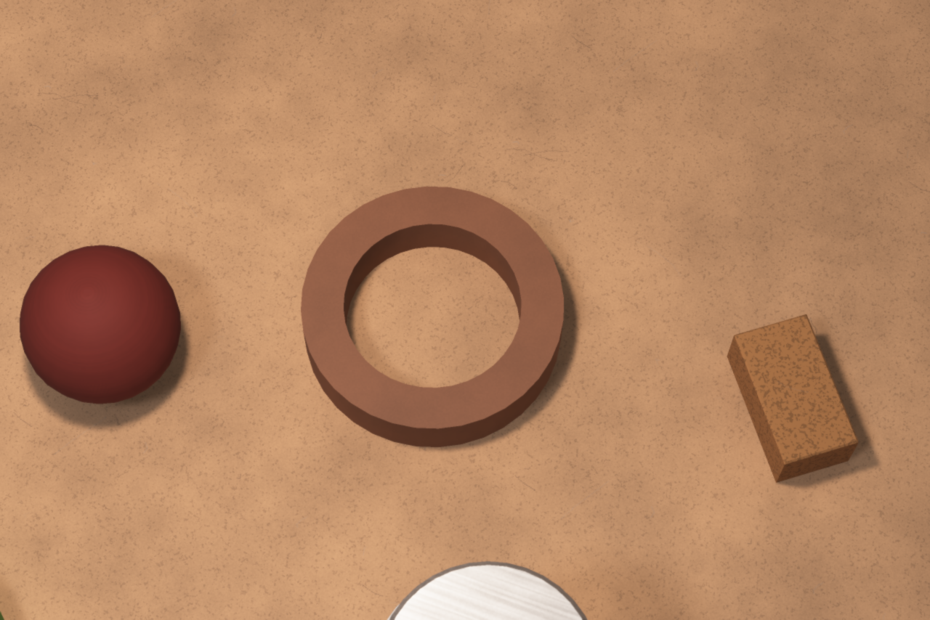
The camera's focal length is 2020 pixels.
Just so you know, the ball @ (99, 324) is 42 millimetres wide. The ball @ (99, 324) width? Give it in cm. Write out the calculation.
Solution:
Physical size = 4.2 cm (as stated)
There's nothing to calculate: the width is 4.2 cm.
